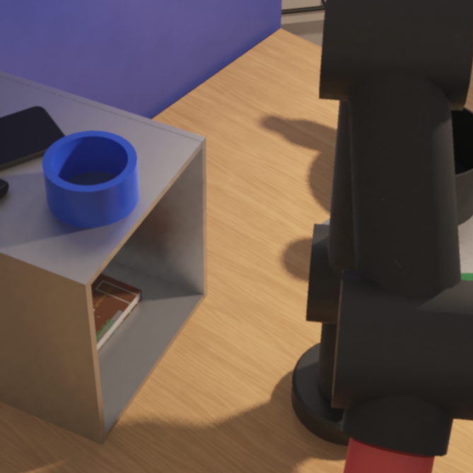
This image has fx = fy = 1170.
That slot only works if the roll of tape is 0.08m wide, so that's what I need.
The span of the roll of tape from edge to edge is 0.09m.
